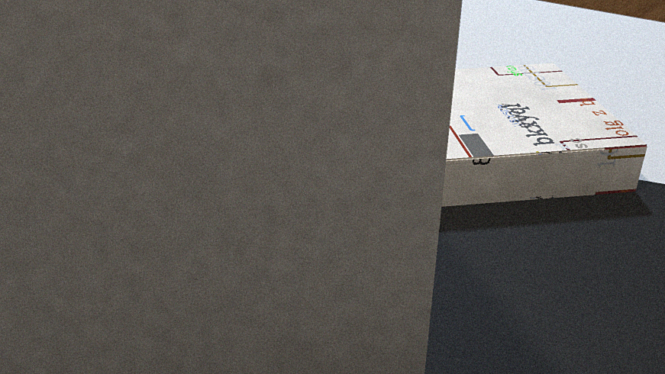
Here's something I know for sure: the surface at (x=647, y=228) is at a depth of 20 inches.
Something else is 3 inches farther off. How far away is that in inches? 23 inches.
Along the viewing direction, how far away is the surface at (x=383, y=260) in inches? Approx. 11.7 inches.
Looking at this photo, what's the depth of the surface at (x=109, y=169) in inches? Approx. 9.3 inches.
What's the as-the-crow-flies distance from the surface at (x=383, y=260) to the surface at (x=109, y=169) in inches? Approx. 4.6 inches.
